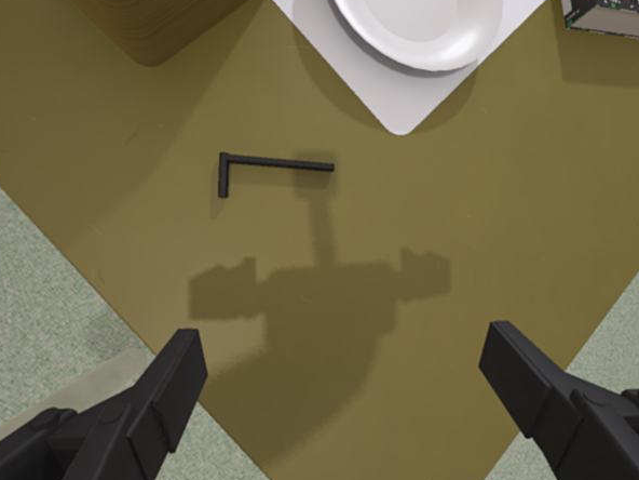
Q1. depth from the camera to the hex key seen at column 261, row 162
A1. Approximately 21.1 centimeters.

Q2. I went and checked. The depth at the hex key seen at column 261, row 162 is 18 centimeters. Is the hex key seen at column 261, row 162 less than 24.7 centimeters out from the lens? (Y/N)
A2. Y.

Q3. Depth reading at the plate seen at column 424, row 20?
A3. Approximately 21.7 centimeters.

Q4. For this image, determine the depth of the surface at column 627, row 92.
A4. Approximately 26.2 centimeters.

